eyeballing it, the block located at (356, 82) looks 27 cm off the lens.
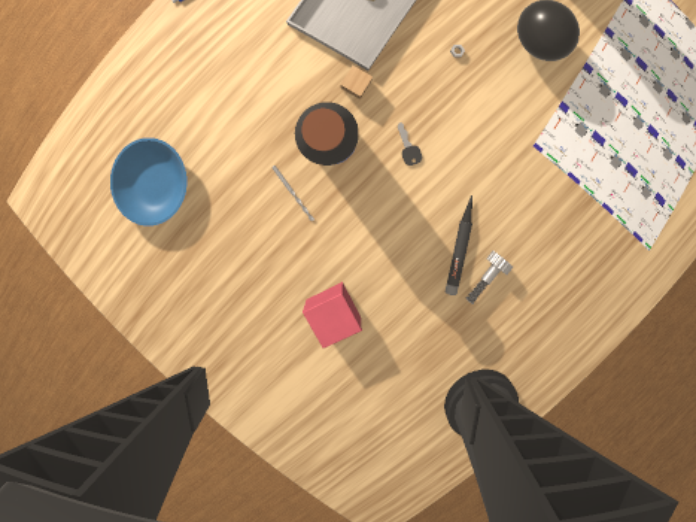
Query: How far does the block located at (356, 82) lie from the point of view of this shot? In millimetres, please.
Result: roughly 414 millimetres
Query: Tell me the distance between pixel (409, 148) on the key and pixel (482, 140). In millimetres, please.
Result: roughly 80 millimetres
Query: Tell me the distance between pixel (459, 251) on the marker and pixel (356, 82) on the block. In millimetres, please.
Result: roughly 202 millimetres
